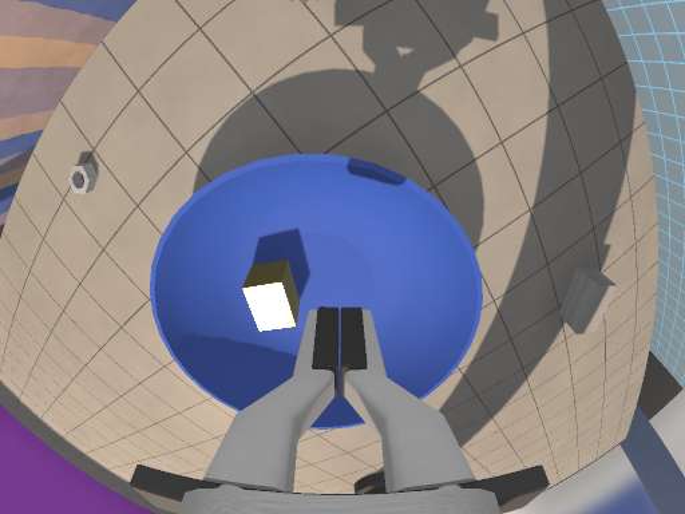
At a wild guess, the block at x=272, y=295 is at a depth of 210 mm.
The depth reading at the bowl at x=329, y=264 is 197 mm.
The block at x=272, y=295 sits 172 mm from the camera.
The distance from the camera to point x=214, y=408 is 269 mm.
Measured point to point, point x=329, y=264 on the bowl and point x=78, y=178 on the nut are 189 mm apart.
